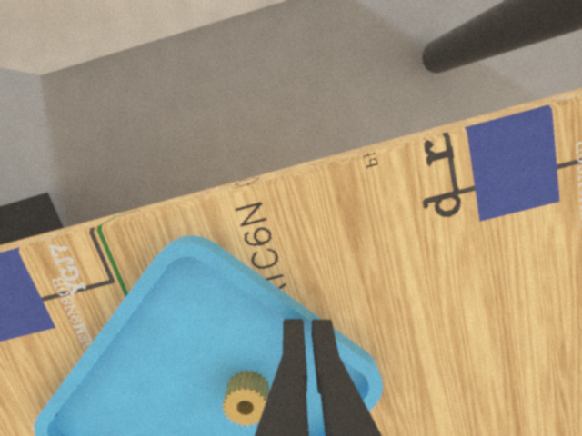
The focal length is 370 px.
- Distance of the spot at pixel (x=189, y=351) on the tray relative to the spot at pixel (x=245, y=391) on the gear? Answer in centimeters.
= 3.5
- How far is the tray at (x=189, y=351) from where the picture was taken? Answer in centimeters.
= 18.5
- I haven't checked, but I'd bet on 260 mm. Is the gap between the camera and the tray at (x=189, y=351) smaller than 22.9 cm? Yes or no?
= Yes
